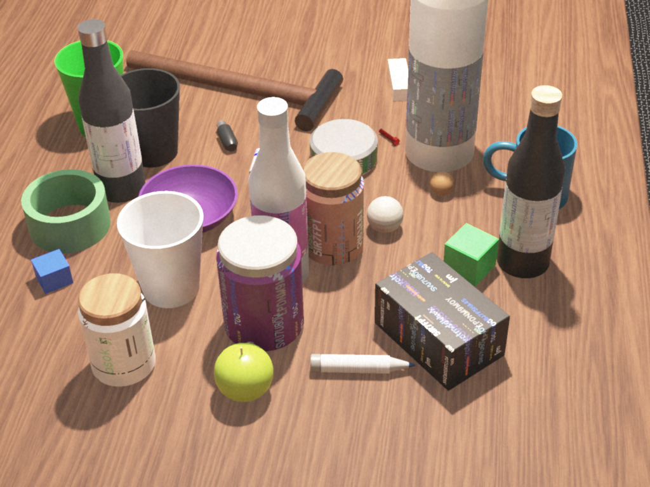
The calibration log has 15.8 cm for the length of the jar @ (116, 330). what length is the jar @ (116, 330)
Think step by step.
True size ~ 15.8 cm (from the question)
Answer: 15.8 cm
